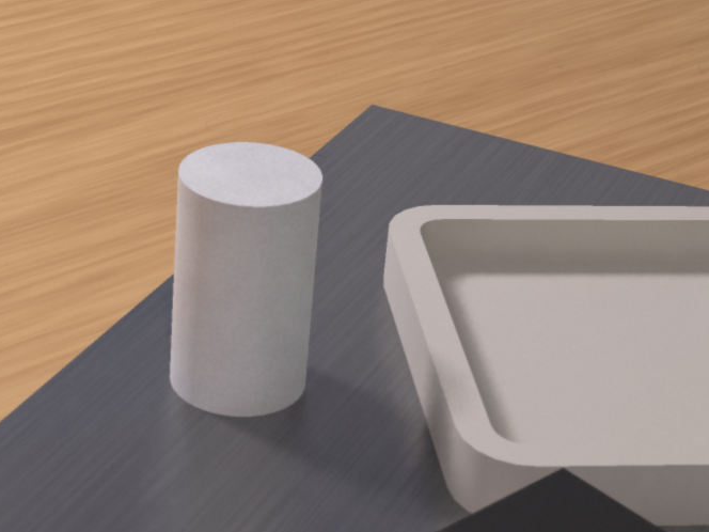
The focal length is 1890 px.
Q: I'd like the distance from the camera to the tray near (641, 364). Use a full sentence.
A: The distance from the camera to the tray near (641, 364) is 43 cm.
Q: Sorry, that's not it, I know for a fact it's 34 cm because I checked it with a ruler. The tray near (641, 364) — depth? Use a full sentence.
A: The tray near (641, 364) has a depth from the camera of 34 cm.
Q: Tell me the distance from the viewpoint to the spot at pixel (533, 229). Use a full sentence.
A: The spot at pixel (533, 229) is at a depth of 37 cm.
